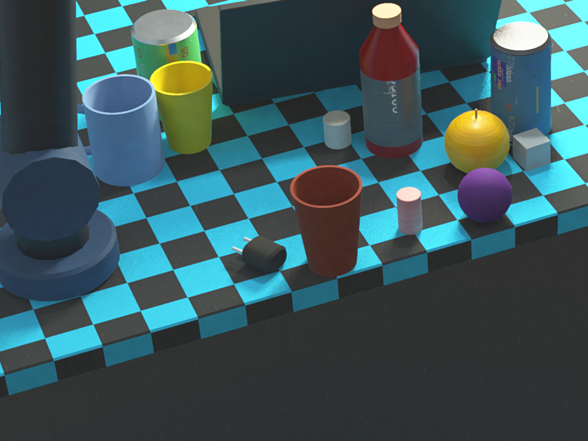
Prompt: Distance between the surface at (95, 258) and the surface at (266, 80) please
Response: 0.35 meters

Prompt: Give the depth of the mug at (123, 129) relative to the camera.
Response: 2.05 meters

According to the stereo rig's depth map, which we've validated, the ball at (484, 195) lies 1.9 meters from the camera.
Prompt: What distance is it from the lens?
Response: 1.9 meters

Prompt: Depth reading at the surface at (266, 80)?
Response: 2.11 meters

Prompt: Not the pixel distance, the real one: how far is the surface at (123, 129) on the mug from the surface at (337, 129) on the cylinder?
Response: 0.23 meters

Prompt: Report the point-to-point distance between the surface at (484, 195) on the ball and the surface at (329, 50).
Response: 0.29 meters

